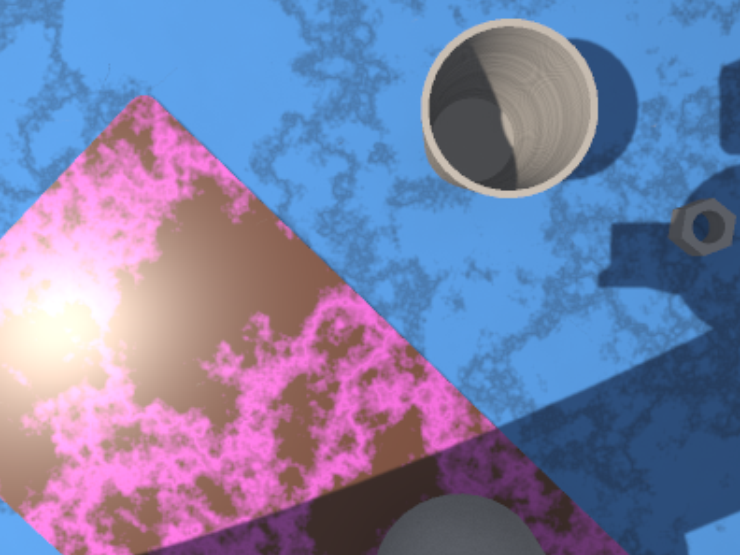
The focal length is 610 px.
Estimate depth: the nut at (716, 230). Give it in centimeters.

31.9 centimetres

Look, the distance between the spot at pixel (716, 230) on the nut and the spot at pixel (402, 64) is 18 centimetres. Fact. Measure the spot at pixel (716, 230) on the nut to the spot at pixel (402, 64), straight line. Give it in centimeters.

18 centimetres

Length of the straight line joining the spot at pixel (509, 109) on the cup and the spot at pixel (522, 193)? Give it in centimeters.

8.3 centimetres

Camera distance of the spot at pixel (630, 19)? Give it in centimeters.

31.2 centimetres

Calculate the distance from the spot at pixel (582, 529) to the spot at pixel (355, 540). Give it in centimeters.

11.9 centimetres

